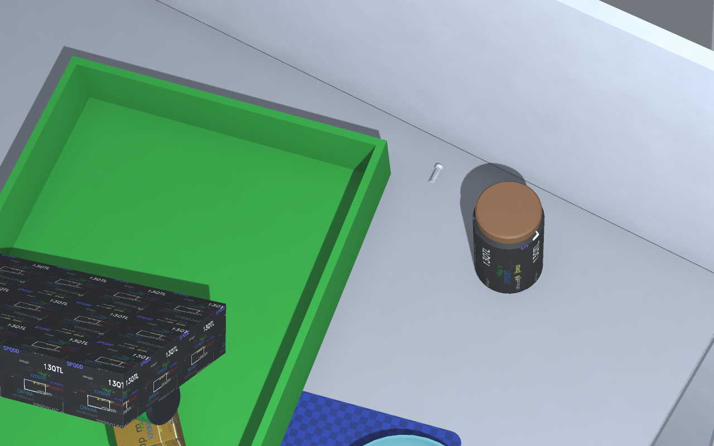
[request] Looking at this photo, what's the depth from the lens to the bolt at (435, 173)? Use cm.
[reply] About 200cm
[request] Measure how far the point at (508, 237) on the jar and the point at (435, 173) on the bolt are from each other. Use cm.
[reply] About 21cm
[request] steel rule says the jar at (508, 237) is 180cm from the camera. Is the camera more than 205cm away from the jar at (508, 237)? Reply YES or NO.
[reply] NO
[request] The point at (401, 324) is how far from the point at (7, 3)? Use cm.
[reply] About 68cm
